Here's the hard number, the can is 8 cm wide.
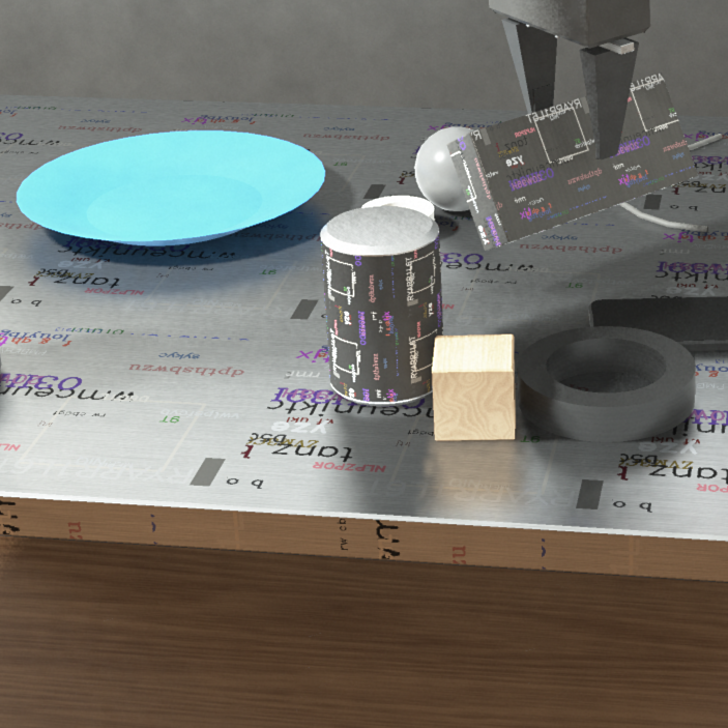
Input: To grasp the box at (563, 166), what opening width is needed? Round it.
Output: 9 cm
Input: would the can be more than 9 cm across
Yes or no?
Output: No
